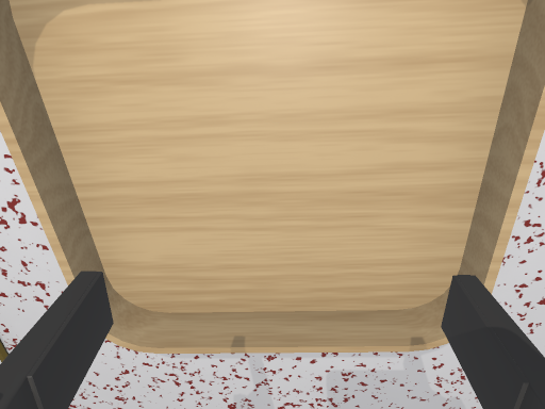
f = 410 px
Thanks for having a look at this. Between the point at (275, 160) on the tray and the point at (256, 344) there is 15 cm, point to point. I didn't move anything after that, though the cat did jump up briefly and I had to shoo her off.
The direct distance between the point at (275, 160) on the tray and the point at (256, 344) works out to 15 cm.
